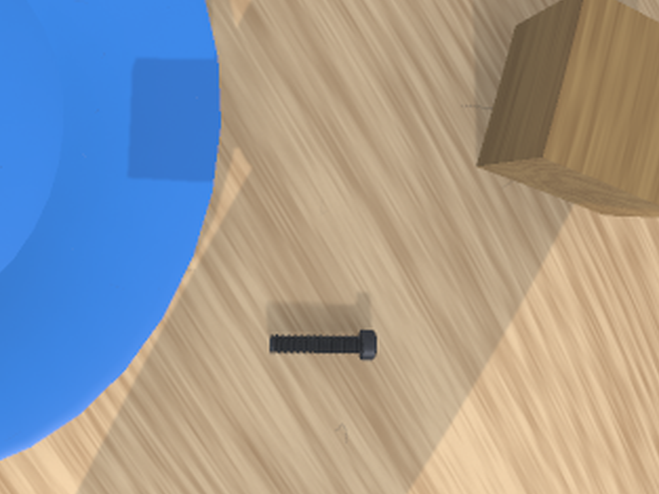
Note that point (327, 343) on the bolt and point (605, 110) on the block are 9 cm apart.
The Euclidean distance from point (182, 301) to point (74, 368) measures 3 cm.
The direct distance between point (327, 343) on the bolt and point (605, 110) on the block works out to 9 cm.
